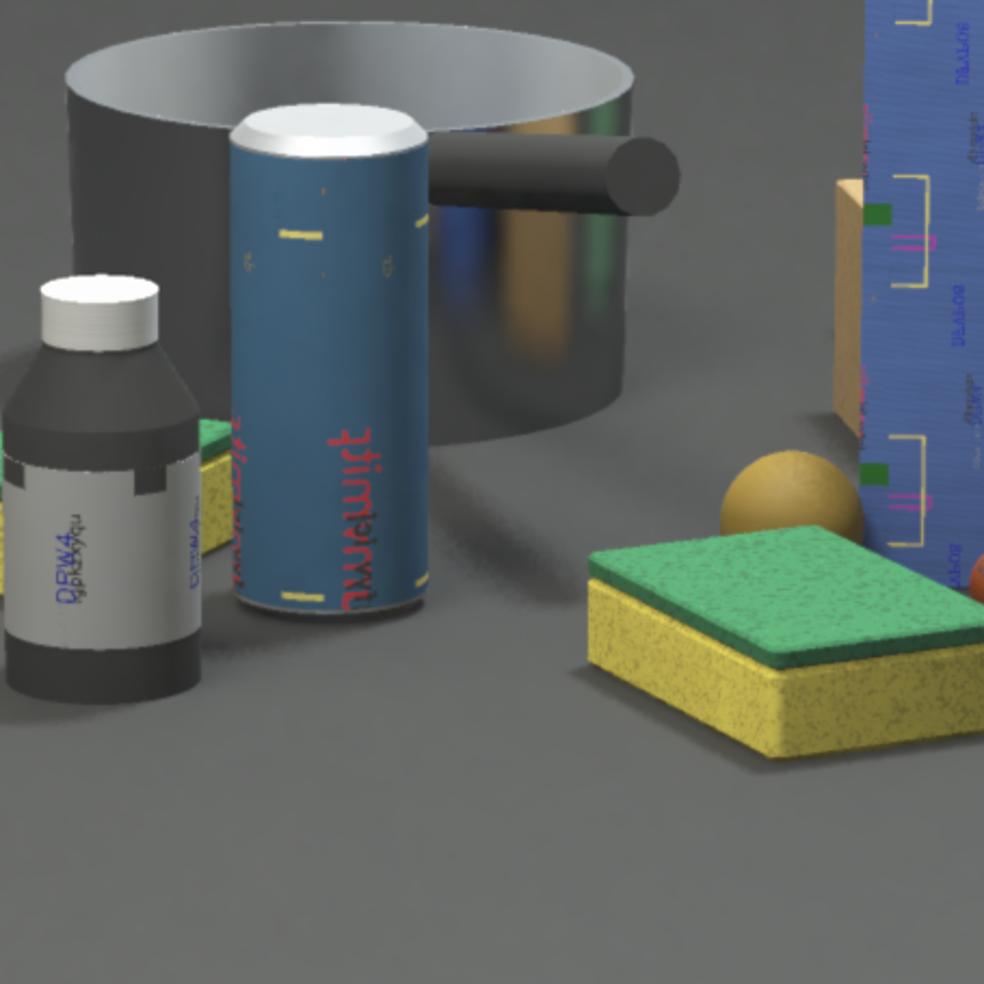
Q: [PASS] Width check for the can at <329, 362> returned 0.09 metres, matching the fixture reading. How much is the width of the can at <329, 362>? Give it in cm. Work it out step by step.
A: Real size = 9.0 cm, as given
So the width is 9.0 cm.
